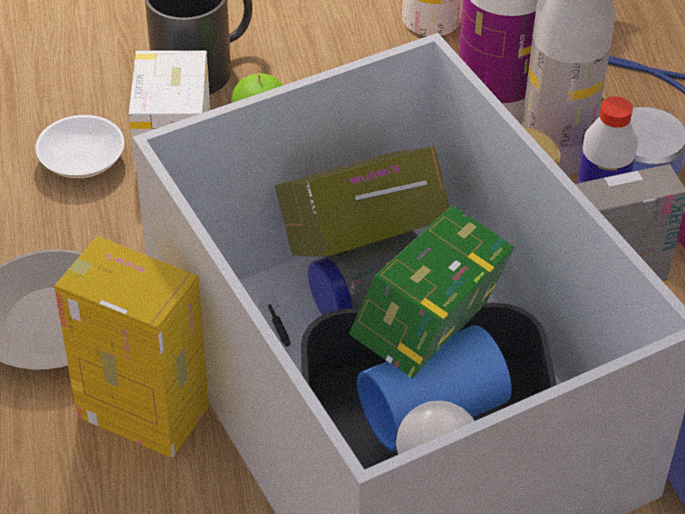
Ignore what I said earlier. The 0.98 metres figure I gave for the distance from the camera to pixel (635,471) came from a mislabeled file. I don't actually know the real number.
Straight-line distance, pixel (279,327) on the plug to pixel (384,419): 0.16 metres.
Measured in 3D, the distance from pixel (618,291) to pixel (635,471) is 0.15 metres.
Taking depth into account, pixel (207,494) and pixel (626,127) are 0.52 metres apart.
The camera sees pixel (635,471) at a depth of 1.32 metres.
